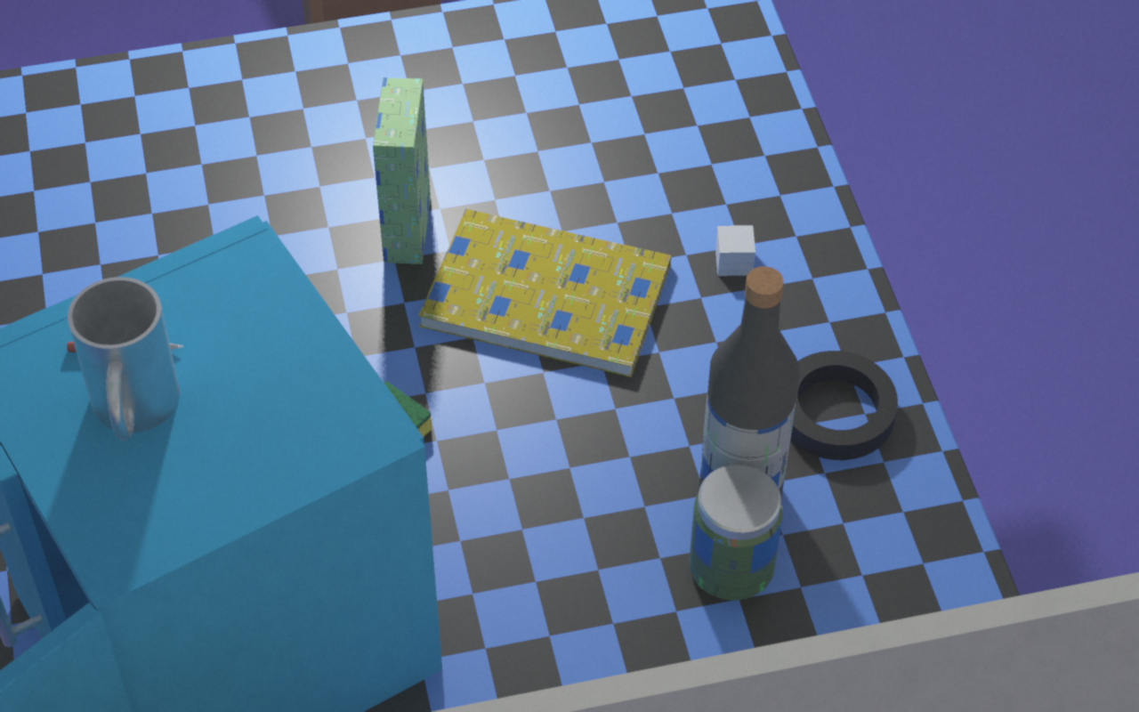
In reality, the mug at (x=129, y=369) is 0.07 m wide.
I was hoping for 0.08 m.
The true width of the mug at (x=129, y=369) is 0.07 m.
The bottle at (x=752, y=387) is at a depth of 1.81 m.
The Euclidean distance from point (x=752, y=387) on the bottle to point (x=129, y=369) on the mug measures 0.53 m.
